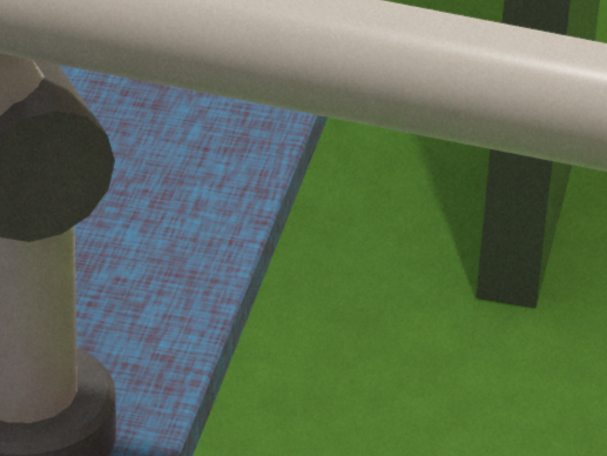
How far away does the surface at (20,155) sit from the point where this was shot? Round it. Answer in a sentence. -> In camera coordinates, the surface at (20,155) has a depth of 1.2 metres.
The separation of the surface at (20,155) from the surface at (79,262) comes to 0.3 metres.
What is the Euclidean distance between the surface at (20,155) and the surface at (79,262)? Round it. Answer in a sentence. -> The segment joining the surface at (20,155) and the surface at (79,262) has a length of 0.3 metres.
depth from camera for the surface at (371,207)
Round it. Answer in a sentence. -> The camera sees the surface at (371,207) at a depth of 3.3 metres.
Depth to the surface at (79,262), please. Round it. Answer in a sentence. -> Along the camera's viewing axis, the surface at (79,262) is 1.6 metres out.
